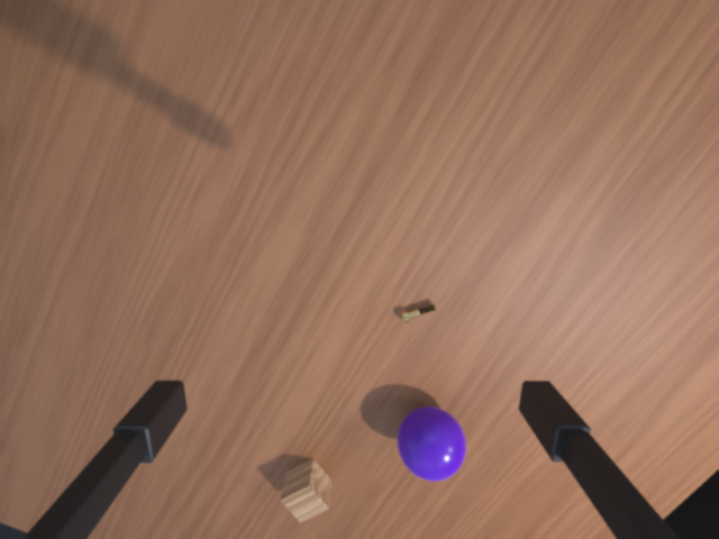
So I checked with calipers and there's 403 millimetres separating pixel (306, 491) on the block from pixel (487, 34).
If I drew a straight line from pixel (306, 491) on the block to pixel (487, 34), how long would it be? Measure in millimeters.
403 millimetres
